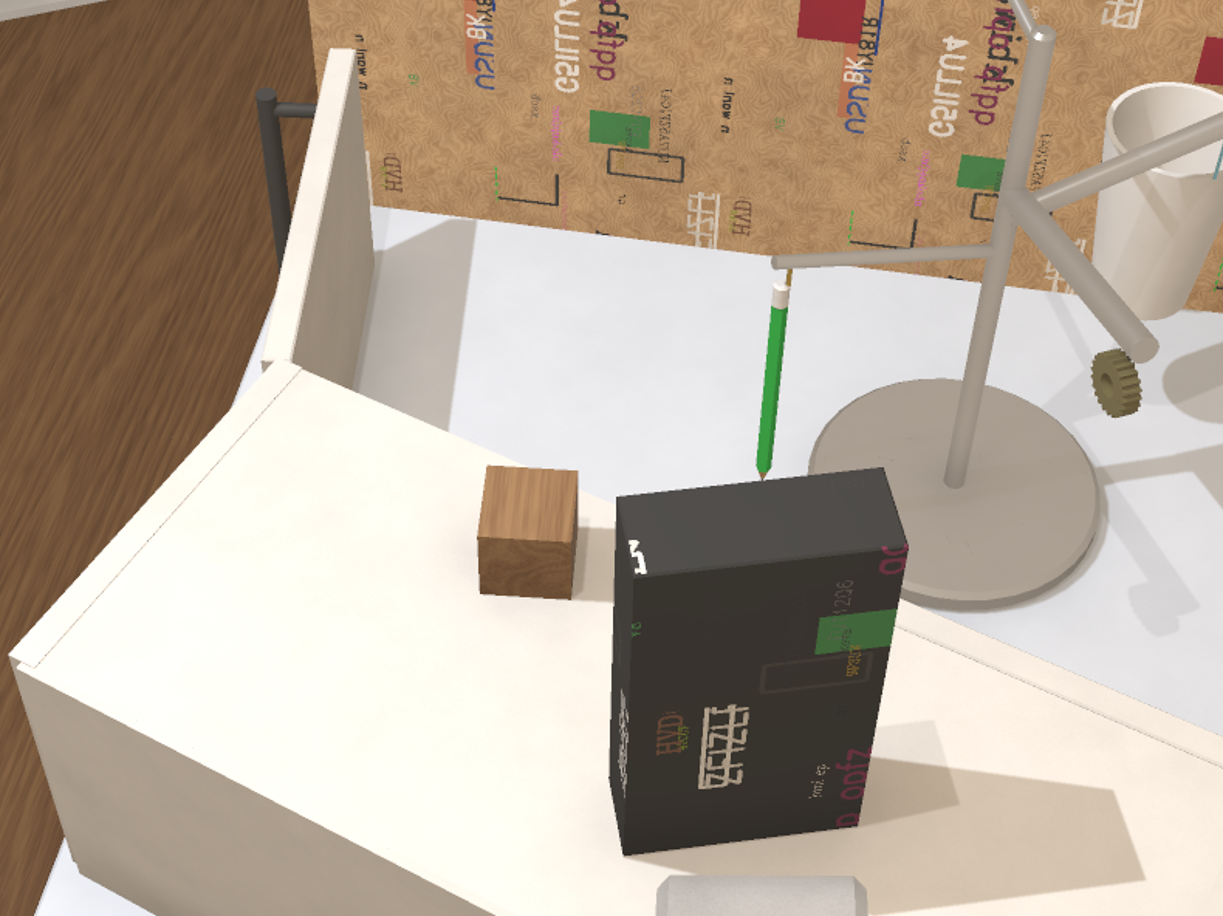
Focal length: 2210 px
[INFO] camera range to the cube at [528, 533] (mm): 887
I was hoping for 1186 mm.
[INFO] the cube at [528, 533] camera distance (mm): 887
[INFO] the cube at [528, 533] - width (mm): 39
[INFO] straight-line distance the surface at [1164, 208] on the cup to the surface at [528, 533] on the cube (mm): 370
